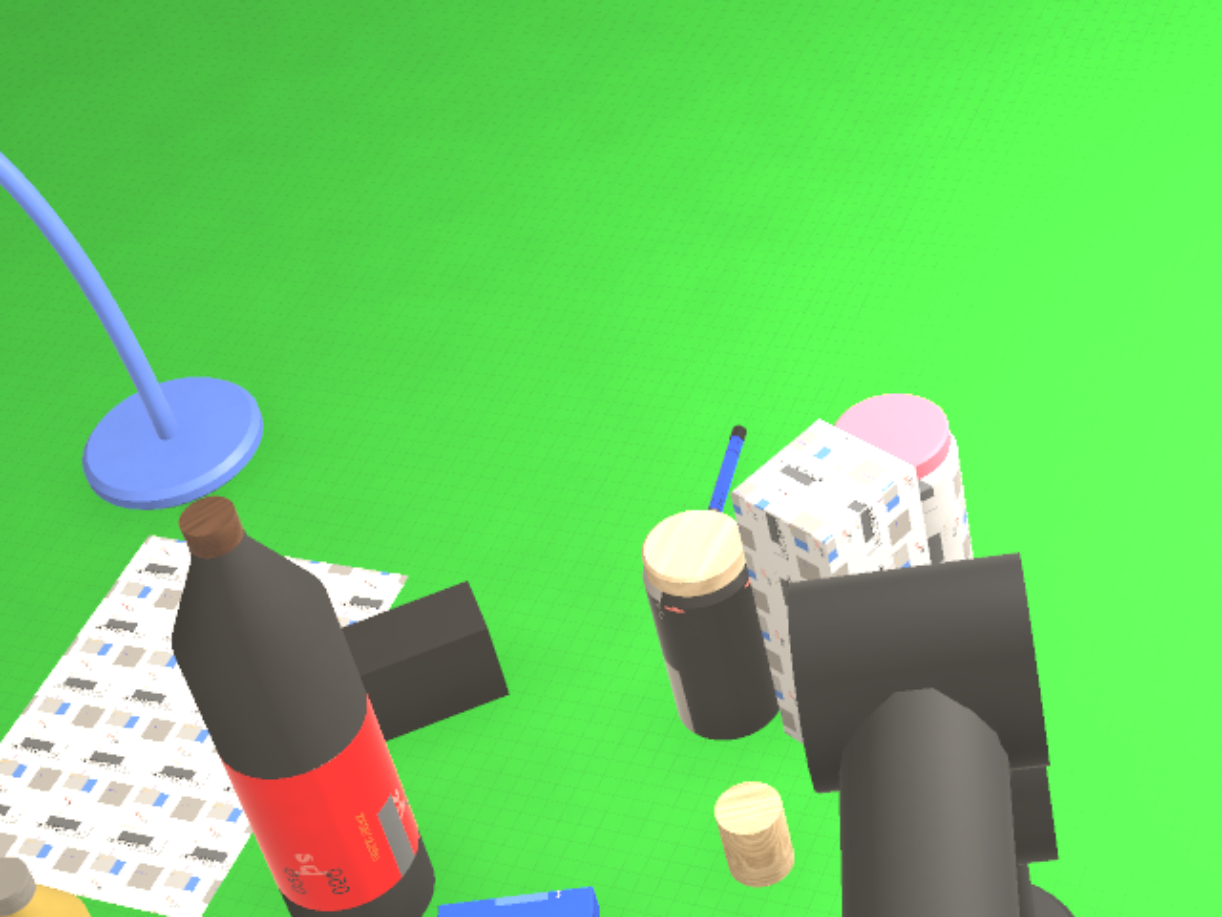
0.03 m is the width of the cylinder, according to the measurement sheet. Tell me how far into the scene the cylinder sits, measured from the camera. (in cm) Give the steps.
True span = 3.0 cm (given)
Edges: (722, 842), (786, 826)
Apparent span = √((786 - 722)² + (842 - 826)²) = 66 px
Focal length ≈ 2540 px
Depth = focal length × true span / apparent span = 2540 × 3.0 / 66 = 115.5 cm
